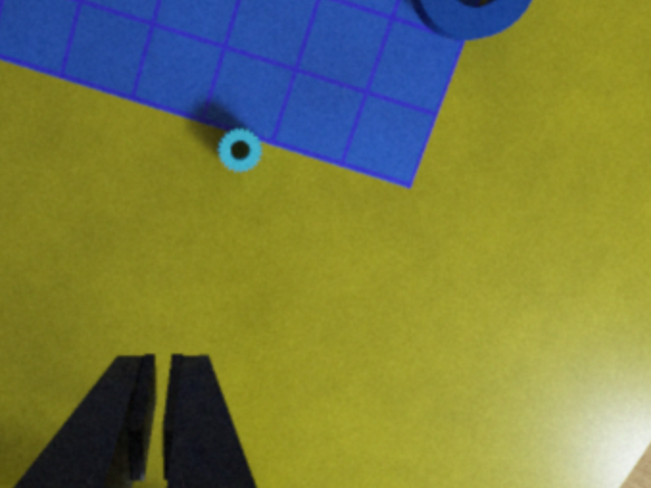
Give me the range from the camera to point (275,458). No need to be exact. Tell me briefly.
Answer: Maybe 47 centimetres.
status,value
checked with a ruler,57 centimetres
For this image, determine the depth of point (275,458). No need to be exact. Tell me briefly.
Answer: You said it's 57 centimetres.
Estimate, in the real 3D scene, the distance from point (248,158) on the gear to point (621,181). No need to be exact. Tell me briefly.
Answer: I get 27 centimetres.
